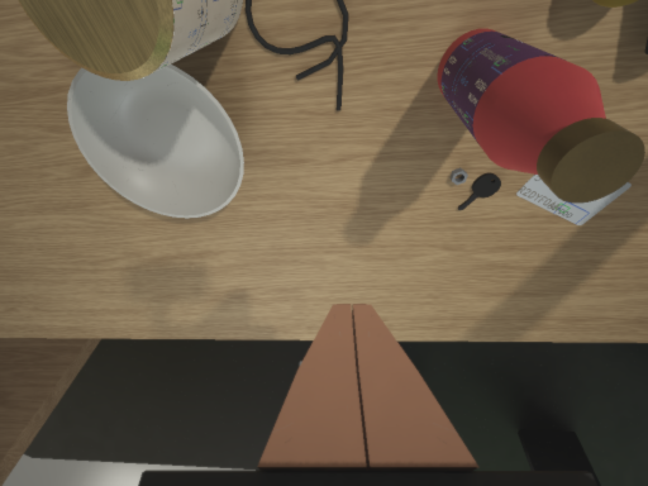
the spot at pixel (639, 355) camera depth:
72 inches
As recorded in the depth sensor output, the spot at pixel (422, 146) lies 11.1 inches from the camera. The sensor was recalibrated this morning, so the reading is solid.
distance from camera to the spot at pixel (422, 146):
11.1 inches
